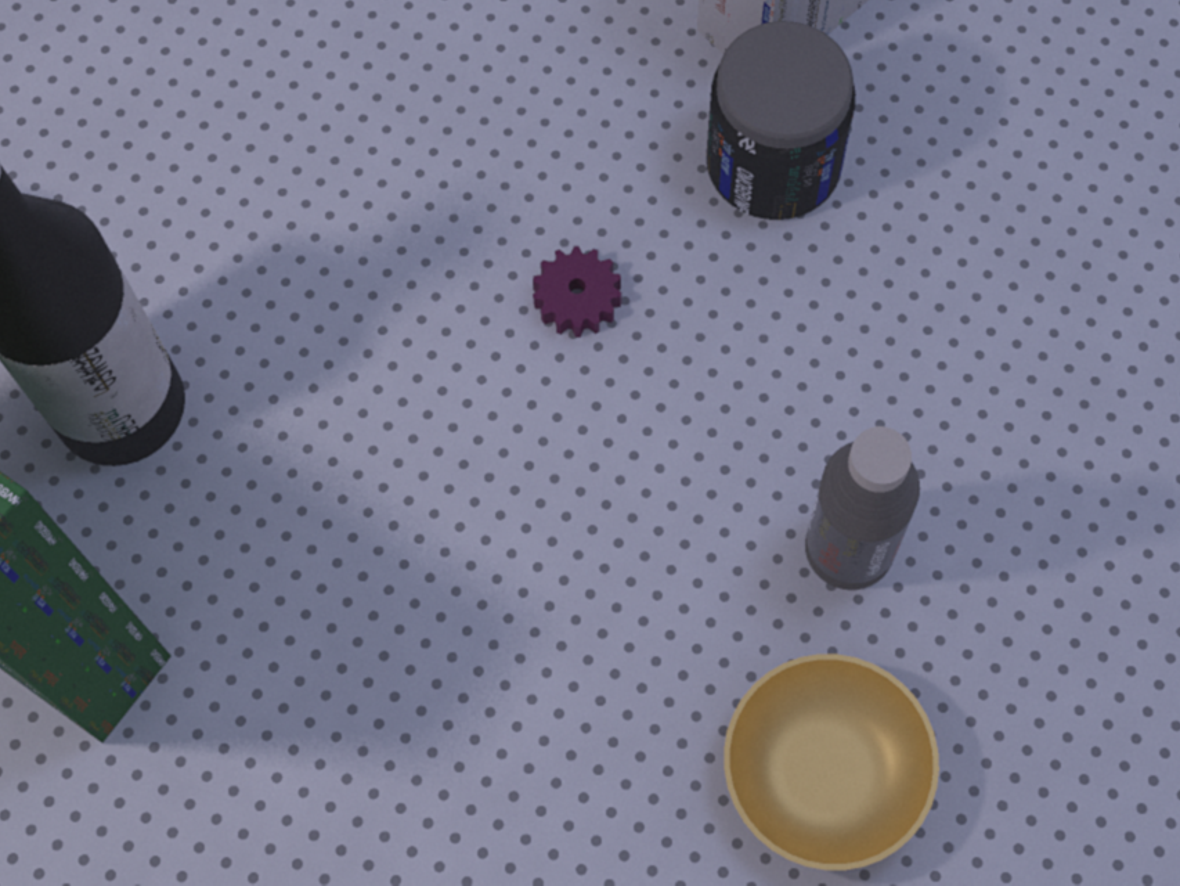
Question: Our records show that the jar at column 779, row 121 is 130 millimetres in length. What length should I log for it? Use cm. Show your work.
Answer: True span ≈ 13.0 cm, as given
Answer: 13.0 cm
